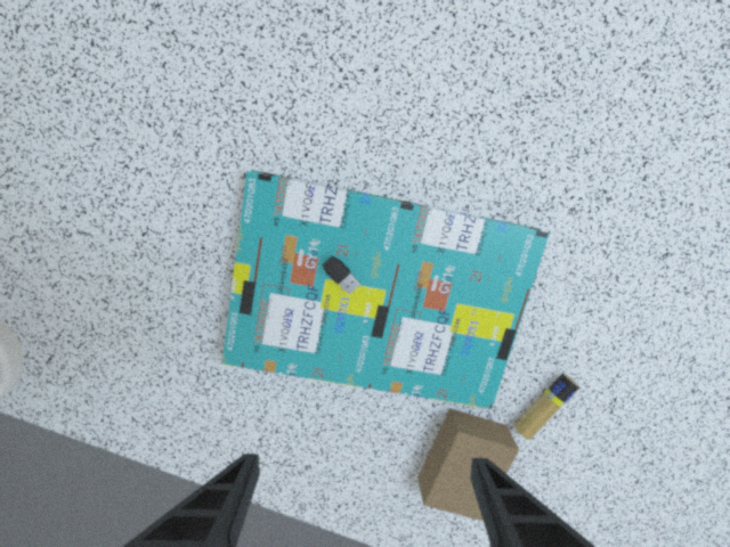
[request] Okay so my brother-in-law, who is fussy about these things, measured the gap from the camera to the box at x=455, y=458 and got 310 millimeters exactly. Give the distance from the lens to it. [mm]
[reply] Using the given value, 310 millimeters.
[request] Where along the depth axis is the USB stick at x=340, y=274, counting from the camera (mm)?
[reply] It's 278 millimeters away.
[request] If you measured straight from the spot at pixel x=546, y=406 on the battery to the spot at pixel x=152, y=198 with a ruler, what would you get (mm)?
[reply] It comes to 292 millimeters.
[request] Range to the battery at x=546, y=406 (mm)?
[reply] The depth is 319 millimeters.
